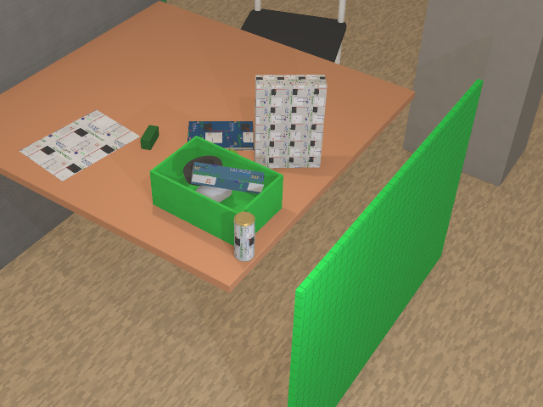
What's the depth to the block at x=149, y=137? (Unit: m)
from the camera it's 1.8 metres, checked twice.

1.8

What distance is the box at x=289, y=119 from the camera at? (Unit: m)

1.69

